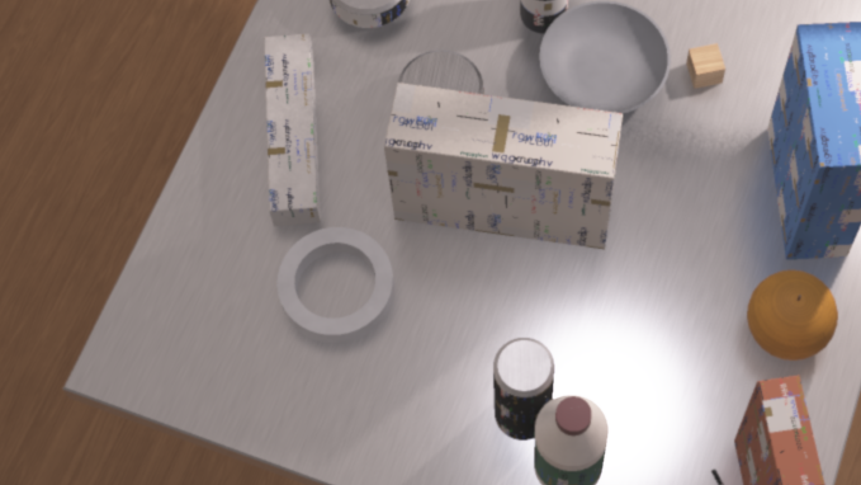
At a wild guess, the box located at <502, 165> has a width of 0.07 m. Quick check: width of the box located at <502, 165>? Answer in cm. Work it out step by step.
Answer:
Distance from the camera ~ 153.2 cm
Endpoints: (385, 148), (612, 181)
Size in the image = sqrt((612 - 385)**2 + (181 - 148)**2) = 229 px
Focal length ~ 1730 px
Real size = distance from the camera * size in the image / focal length = 153.2 * 229 / 1730 = 20.3 cm
